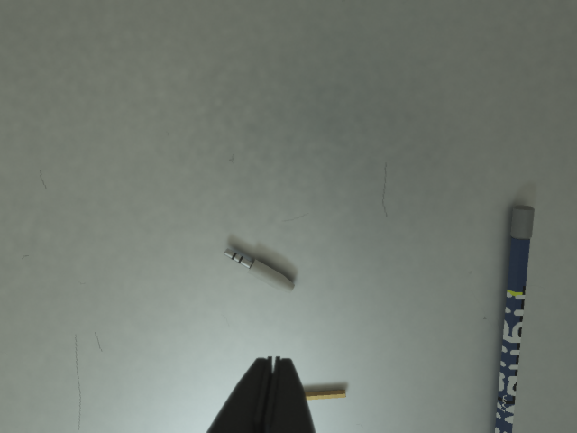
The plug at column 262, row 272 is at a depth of 17.9 cm.
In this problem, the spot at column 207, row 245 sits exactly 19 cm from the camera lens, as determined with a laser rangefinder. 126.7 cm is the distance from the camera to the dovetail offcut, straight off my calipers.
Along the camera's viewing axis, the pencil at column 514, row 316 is 17.8 cm out.
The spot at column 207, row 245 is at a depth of 19 cm.
